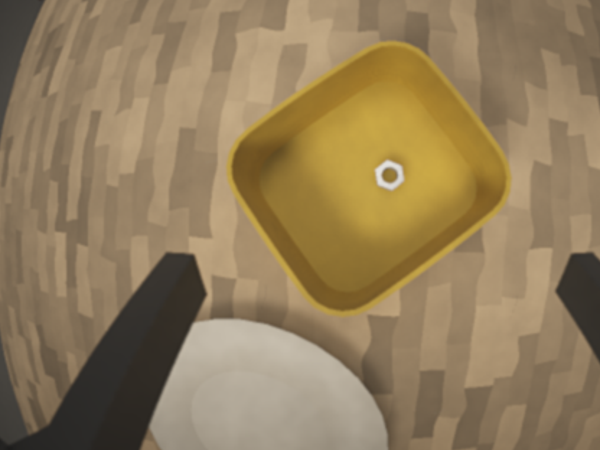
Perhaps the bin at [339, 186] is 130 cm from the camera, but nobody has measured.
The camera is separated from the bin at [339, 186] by 20.4 cm.
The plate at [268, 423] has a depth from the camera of 21.4 cm.
